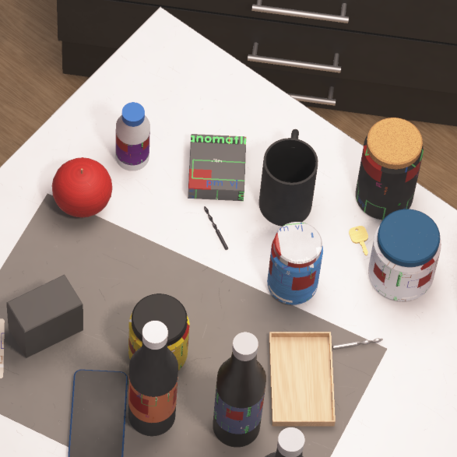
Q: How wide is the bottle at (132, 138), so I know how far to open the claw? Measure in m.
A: 0.04
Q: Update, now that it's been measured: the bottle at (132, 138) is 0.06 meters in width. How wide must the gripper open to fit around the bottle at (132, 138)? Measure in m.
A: 0.06
